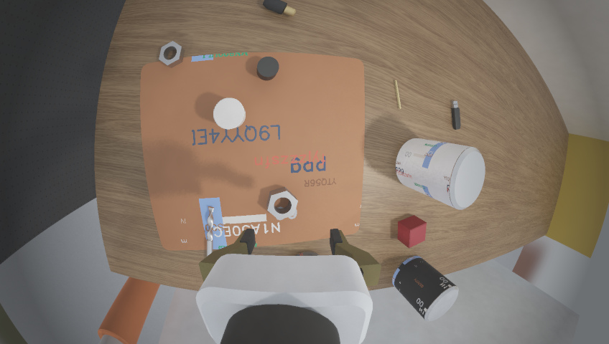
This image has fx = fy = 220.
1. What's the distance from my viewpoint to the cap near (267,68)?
~20.8 centimetres
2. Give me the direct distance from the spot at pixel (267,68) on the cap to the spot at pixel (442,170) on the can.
~21.6 centimetres
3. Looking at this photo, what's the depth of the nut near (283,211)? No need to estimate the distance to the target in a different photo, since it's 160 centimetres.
~25.9 centimetres
